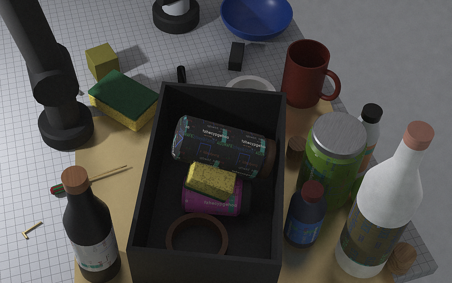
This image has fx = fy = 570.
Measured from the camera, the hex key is 871 millimetres away.
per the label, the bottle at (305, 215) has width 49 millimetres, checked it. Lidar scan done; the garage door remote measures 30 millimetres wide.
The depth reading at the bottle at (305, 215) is 761 millimetres.
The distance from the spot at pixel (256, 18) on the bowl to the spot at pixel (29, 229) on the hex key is 596 millimetres.
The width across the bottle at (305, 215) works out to 49 millimetres.
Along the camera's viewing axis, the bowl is 1137 millimetres out.
